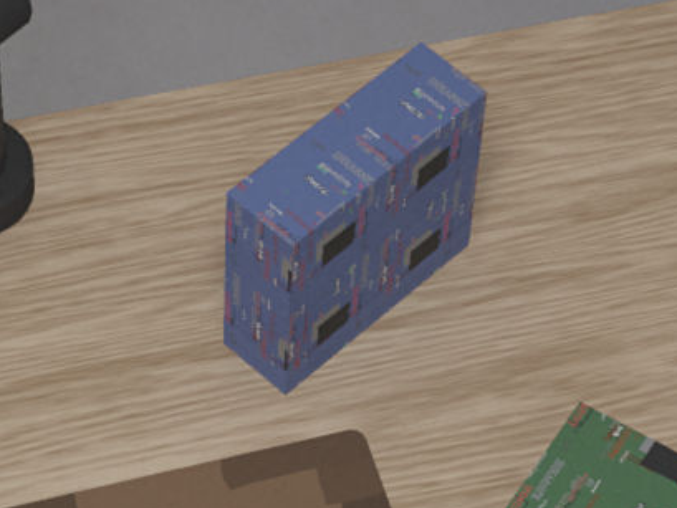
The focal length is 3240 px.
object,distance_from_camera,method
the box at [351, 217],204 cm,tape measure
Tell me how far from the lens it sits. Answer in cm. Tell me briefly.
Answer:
204 cm, going by the figure you gave.
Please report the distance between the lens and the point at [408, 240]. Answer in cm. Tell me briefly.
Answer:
213 cm.
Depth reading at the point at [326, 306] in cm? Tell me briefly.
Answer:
209 cm from the camera.
